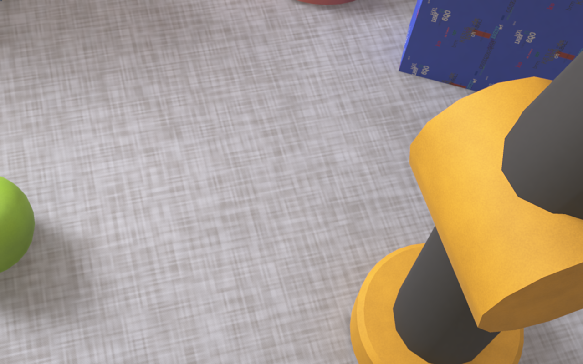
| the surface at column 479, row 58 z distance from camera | 24 inches. |
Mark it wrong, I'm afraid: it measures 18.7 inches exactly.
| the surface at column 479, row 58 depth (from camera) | 18.7 inches. |
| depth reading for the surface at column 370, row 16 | 20.8 inches. |
